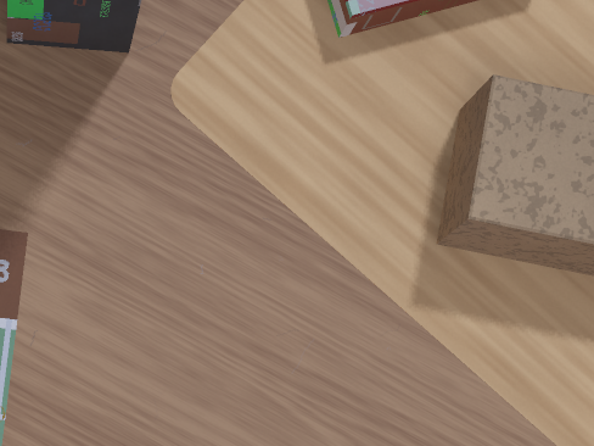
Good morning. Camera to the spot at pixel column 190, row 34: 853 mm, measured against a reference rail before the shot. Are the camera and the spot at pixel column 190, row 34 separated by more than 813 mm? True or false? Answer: true
